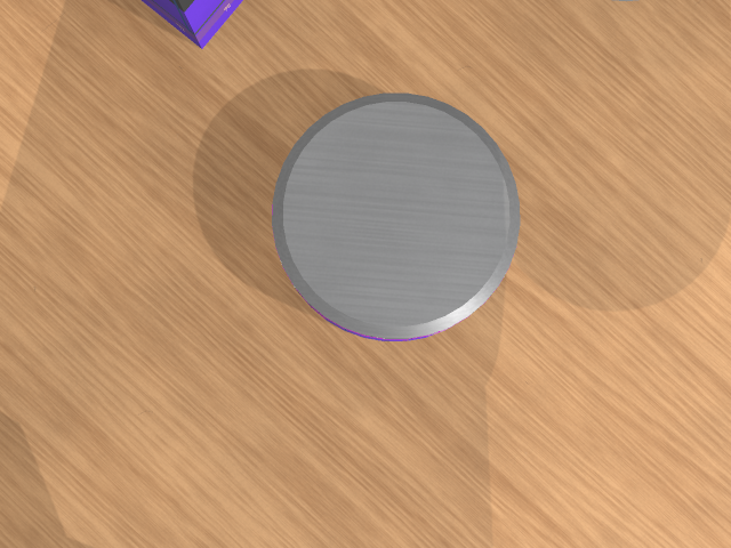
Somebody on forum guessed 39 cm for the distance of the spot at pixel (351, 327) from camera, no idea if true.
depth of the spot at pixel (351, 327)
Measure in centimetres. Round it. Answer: 42
